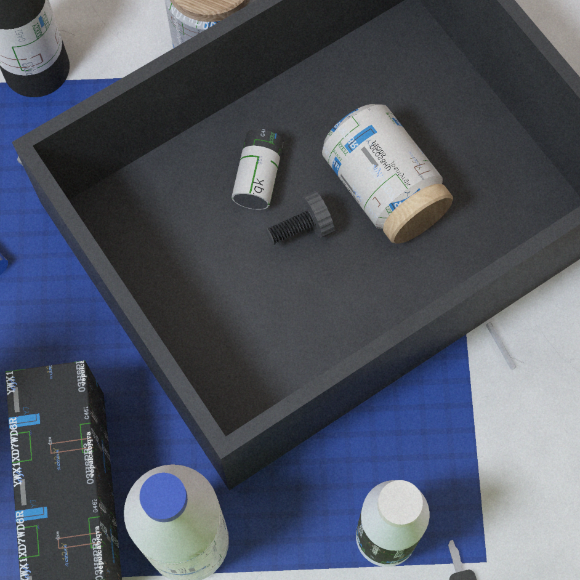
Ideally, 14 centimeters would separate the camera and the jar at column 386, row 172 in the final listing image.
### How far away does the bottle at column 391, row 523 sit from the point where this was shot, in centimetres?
85.9 centimetres

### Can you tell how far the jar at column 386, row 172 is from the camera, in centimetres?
103.1 centimetres

